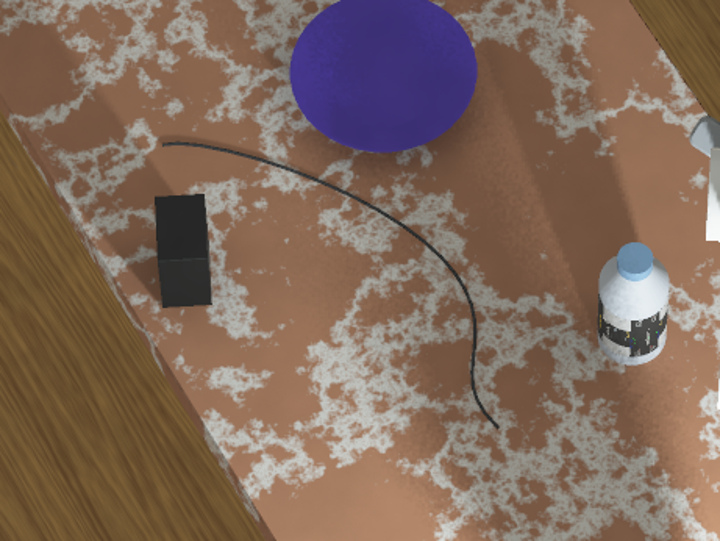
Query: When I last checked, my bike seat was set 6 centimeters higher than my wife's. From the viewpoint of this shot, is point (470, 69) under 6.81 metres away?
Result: yes
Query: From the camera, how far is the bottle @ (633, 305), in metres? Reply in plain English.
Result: It's 4.66 metres away.
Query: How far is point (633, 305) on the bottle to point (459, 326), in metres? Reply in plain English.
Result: Approximately 0.18 metres.
